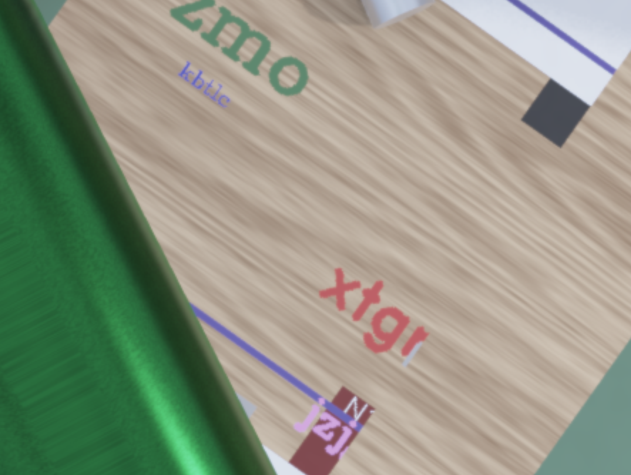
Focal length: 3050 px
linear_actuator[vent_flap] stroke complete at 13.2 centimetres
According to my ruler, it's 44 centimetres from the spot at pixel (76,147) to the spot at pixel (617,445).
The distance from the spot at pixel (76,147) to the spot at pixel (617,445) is 44 centimetres.
